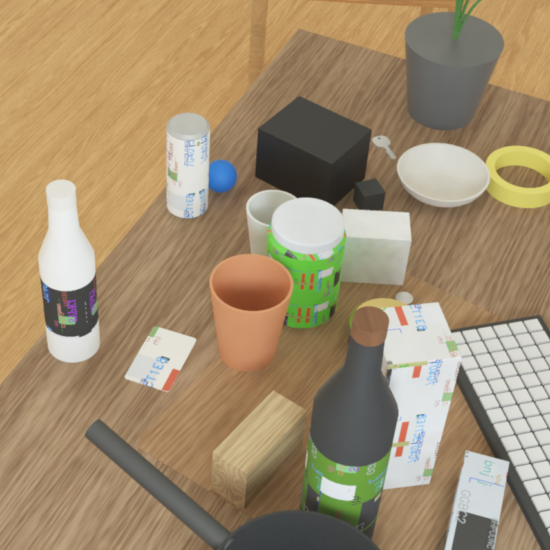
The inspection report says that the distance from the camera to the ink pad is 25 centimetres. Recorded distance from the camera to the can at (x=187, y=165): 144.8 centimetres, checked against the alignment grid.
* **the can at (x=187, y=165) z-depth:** 144.8 centimetres
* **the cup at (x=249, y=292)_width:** 8 centimetres
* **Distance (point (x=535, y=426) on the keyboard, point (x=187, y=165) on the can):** 50.8 centimetres
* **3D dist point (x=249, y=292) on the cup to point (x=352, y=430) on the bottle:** 33.9 centimetres
